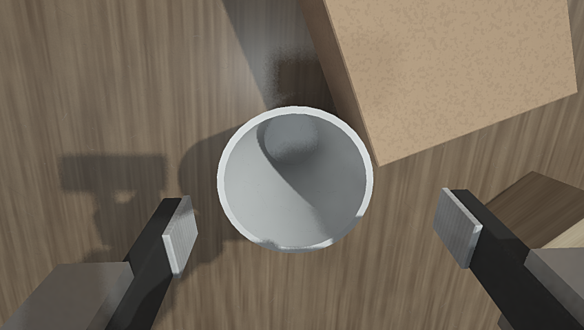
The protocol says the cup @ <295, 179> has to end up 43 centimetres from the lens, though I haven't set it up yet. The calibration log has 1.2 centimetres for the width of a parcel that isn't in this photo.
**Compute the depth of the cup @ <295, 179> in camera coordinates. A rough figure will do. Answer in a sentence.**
That's 21 centimetres.

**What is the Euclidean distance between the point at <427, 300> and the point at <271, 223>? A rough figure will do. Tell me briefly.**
Straight line: 21 centimetres.

